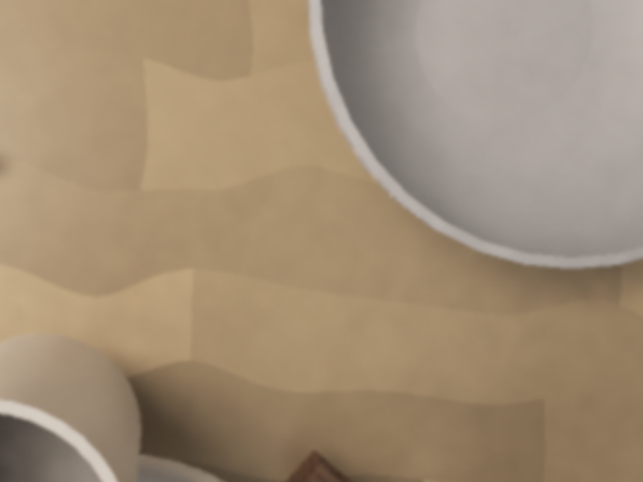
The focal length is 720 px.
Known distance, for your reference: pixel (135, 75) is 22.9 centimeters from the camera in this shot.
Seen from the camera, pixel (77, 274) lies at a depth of 22.7 centimeters.
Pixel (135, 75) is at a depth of 22.9 centimeters.
